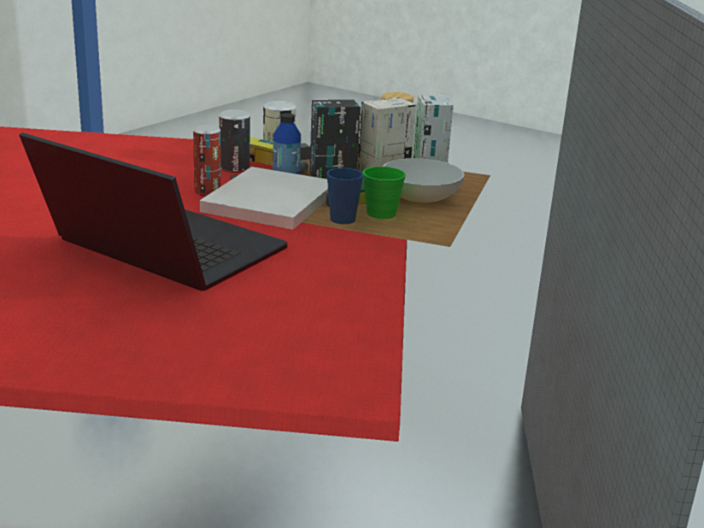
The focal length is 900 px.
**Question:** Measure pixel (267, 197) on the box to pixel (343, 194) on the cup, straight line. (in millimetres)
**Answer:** Approximately 162 mm.

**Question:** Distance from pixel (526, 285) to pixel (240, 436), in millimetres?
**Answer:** I'd say 1268 mm.

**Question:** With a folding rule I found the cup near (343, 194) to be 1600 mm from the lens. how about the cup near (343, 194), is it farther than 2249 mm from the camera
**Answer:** No.

